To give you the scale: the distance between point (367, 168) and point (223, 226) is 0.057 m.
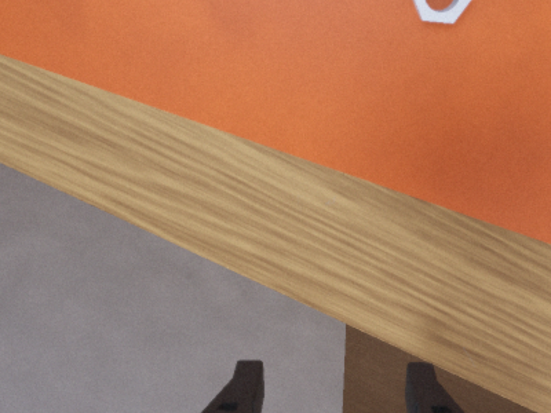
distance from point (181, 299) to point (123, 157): 0.447 m
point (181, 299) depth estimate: 0.607 m
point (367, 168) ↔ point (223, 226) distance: 0.057 m
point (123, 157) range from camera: 0.182 m
